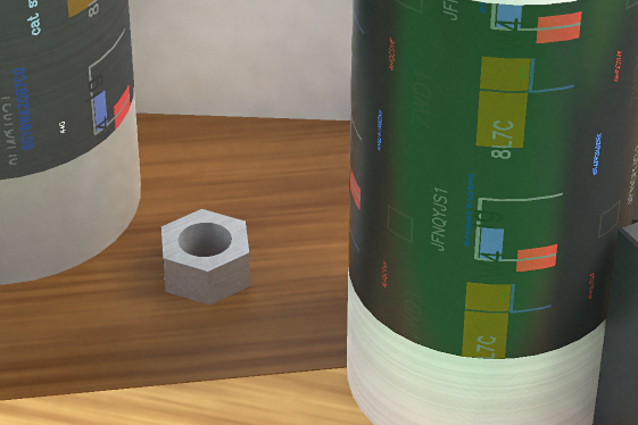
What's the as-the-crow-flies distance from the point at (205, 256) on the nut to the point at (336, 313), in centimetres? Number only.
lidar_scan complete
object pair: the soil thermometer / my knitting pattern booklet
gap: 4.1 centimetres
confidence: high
4.8
